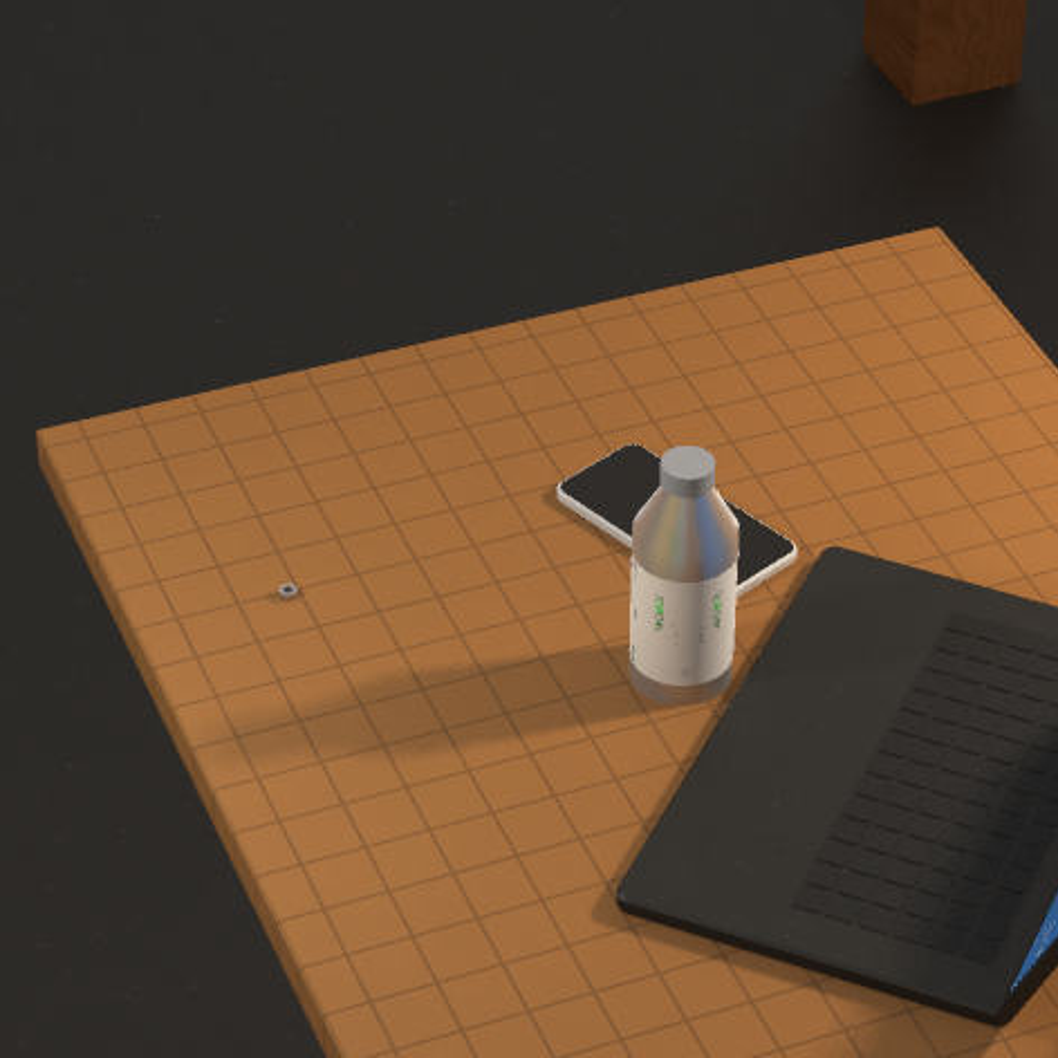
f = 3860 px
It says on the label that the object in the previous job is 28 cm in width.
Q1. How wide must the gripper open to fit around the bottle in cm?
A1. 6

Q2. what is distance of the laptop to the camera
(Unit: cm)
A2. 212

